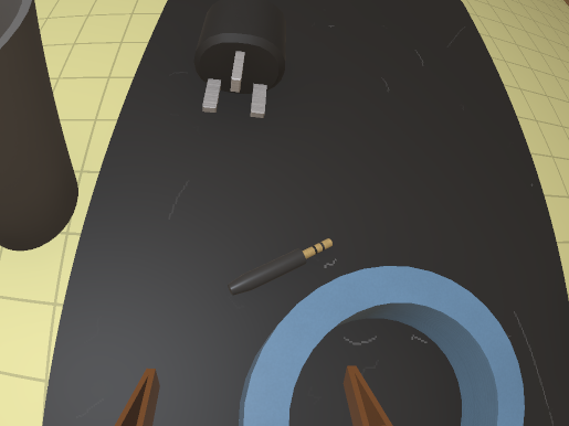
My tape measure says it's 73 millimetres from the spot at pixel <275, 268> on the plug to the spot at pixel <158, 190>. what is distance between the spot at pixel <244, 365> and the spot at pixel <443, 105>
219 millimetres.
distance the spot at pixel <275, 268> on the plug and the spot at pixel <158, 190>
73 millimetres.
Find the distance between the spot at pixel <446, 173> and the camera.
232 millimetres.
